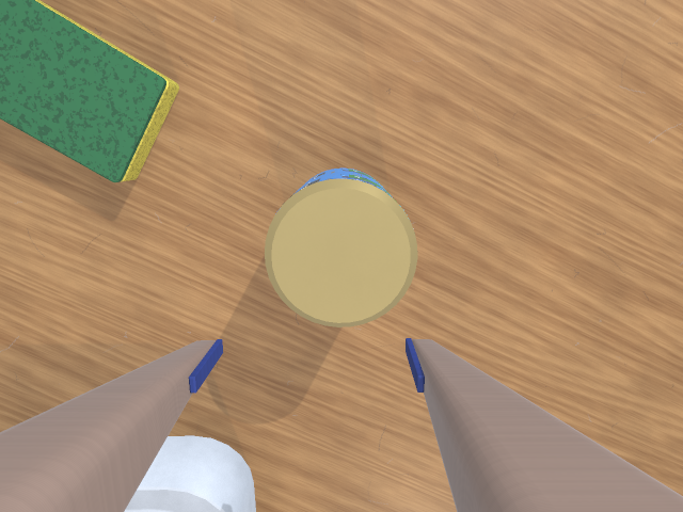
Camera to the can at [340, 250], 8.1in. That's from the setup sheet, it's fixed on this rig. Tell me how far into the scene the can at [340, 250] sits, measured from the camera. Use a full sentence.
The depth of the can at [340, 250] is 8.1in.

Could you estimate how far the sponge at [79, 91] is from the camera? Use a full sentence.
The depth of the sponge at [79, 91] is 10.5in.

